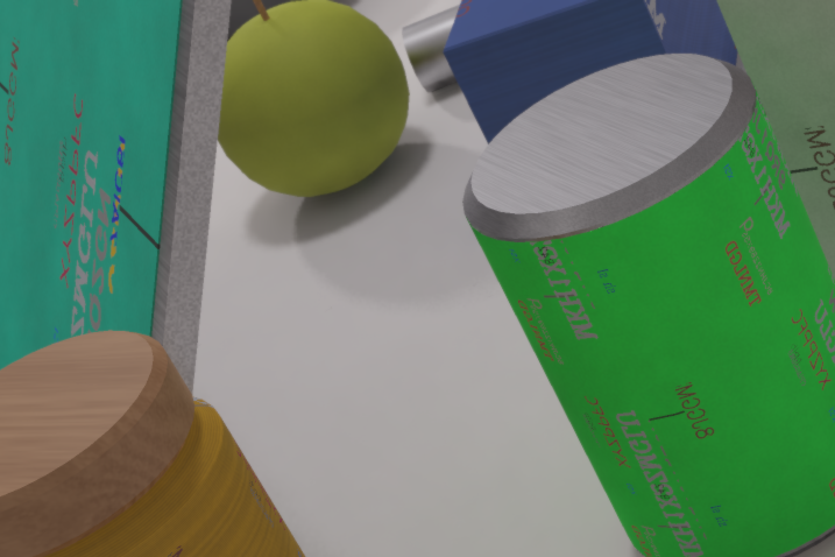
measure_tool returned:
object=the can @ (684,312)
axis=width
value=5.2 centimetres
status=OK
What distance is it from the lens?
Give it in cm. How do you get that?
Actual size ~ 5.2 cm (as stated)
Edges: (551, 385), (822, 250)
Size in pixels = sqrt((822 - 551)**2 + (385 - 250)**2) = 303 px
Focal length ~ 2330 px
Distance from the camera = focal length * actual size / size in pixels = 2330 * 5.2 / 303 = 40.0 cm
